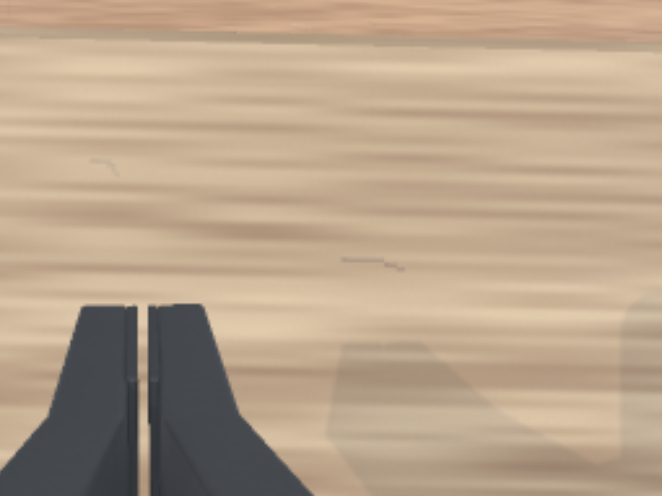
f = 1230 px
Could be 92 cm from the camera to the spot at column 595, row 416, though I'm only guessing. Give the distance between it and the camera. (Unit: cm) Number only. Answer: 20.8
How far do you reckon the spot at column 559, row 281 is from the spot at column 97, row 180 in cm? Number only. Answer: 7.6
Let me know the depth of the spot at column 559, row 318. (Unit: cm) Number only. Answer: 20.6
